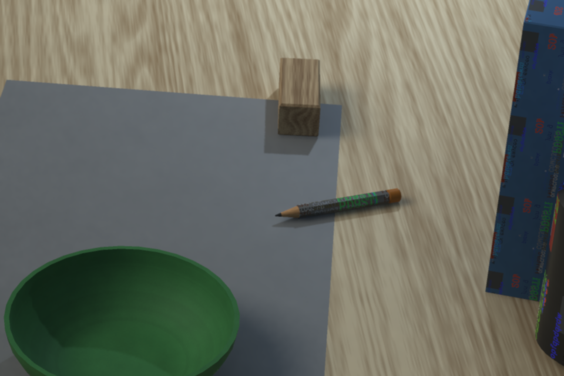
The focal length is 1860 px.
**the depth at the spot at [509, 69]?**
Roughly 141.9 centimetres.

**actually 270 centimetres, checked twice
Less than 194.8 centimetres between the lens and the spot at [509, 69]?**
No.

